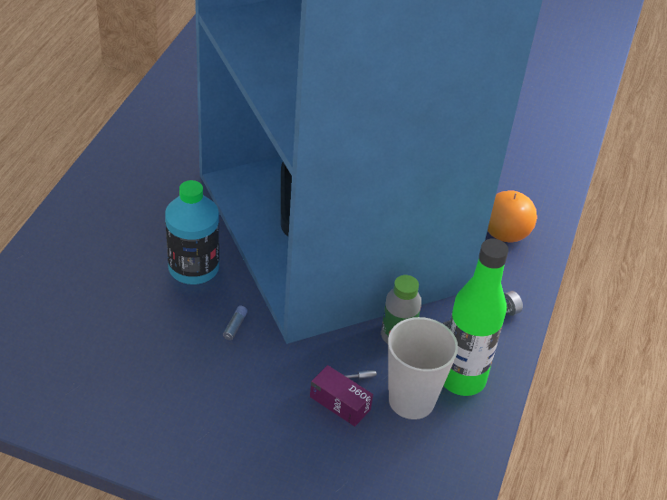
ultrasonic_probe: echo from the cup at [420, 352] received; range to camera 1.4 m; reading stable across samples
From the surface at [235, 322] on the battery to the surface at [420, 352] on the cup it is 0.26 m.
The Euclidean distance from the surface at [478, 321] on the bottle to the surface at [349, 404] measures 0.19 m.
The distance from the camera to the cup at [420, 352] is 1.4 m.
